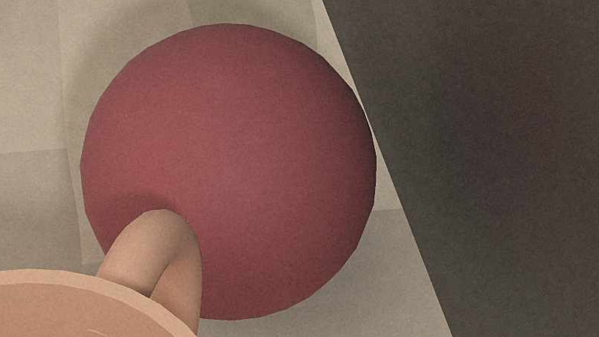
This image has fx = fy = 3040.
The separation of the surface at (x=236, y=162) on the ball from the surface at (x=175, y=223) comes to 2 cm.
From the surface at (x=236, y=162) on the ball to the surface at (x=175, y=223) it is 2 cm.
